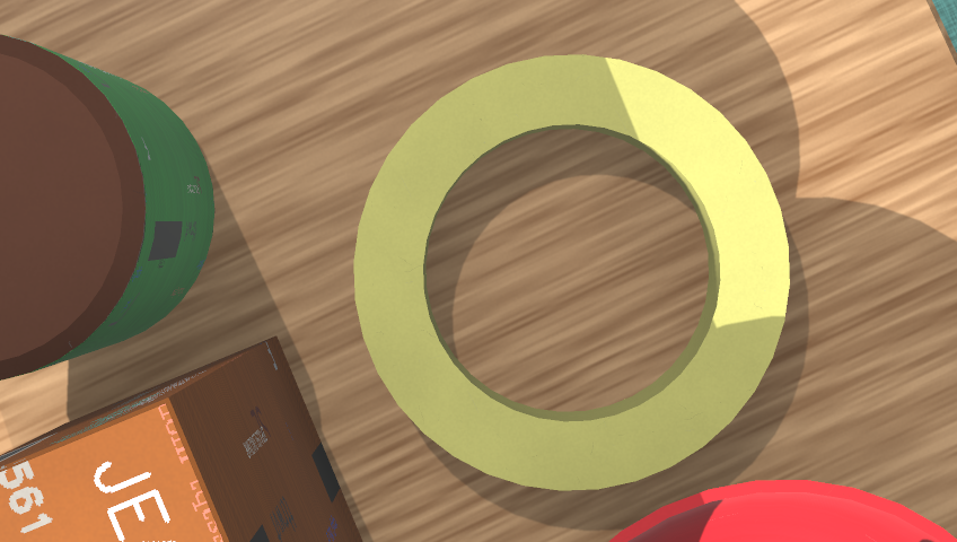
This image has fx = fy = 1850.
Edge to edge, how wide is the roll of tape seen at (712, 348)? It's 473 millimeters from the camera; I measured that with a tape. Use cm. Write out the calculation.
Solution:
Distance from the camera = 47.3 cm (given)
Endpoints: (364, 206), (778, 339)
Size in pixels = sqrt((778 - 364)^2 + (339 - 206)^2) = 435 px
Actual size = distance from the camera * size in pixels / focal length = 47.3 * 435 / 1850 = 11.1 cm
